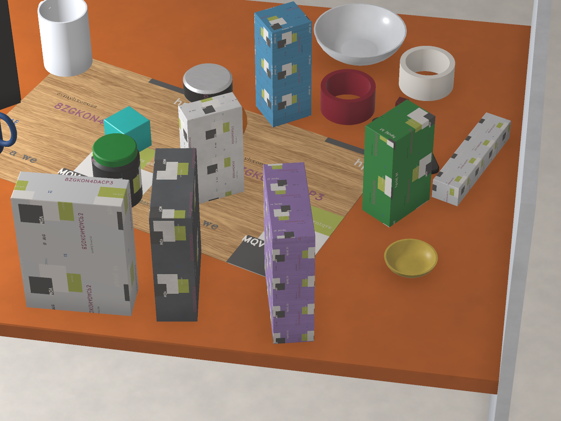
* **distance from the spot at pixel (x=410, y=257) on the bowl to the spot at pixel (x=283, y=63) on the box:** 40 cm
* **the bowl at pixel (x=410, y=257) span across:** 8 cm
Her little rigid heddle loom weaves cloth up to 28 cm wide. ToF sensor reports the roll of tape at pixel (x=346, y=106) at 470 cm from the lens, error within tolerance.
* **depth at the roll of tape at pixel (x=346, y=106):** 470 cm
